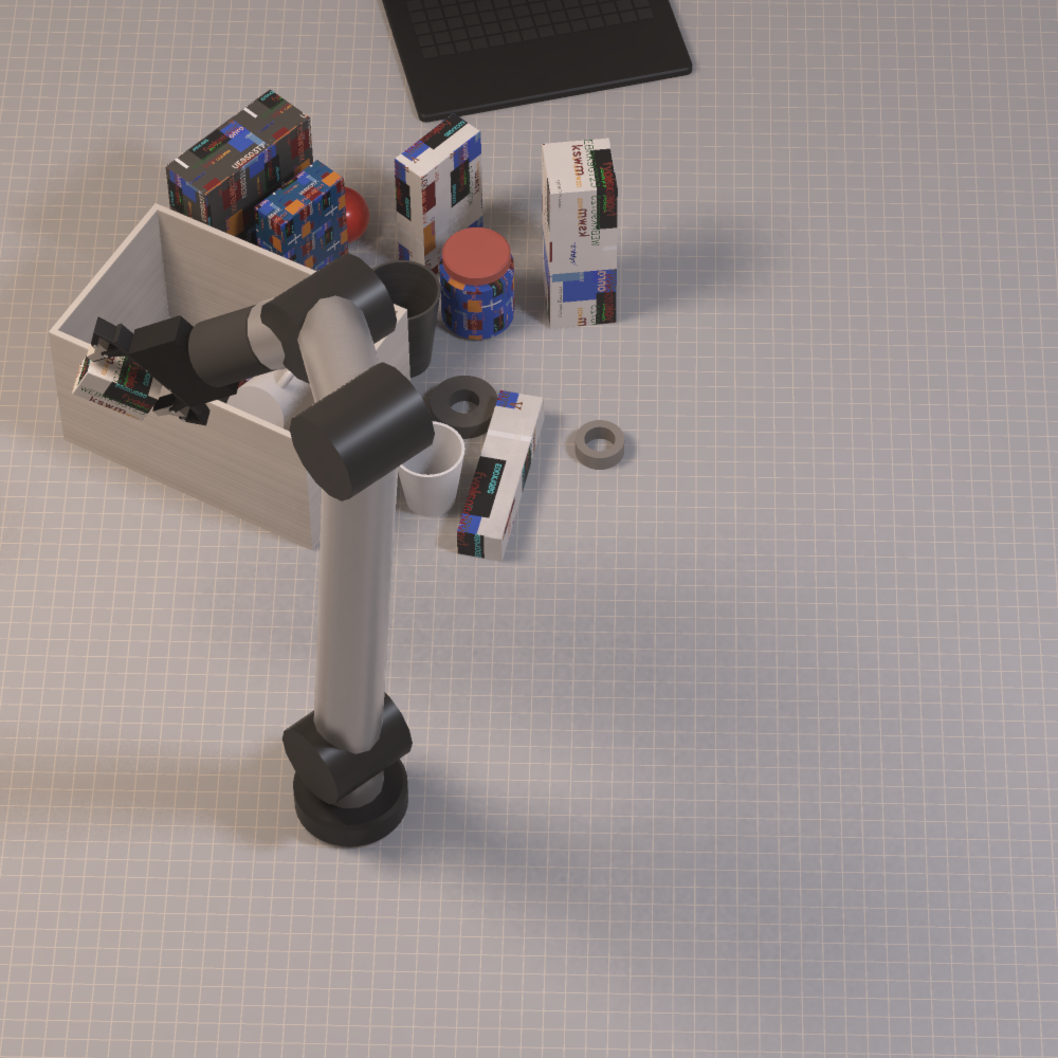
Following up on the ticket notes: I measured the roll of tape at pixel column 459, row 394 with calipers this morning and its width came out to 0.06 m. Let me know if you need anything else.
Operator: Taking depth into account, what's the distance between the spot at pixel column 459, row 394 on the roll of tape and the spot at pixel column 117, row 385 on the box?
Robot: 0.5 m
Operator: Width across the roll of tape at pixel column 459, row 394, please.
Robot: According to the information above, 0.06 m.
